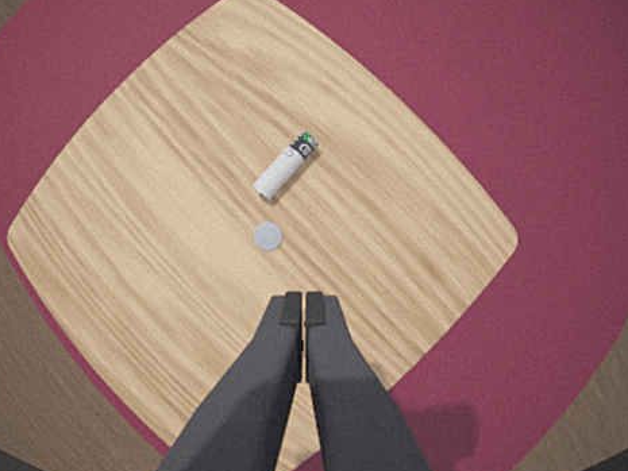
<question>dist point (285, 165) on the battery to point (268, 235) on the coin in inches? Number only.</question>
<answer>1.9</answer>
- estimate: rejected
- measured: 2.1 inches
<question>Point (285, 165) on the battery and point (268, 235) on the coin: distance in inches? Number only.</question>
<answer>2.1</answer>
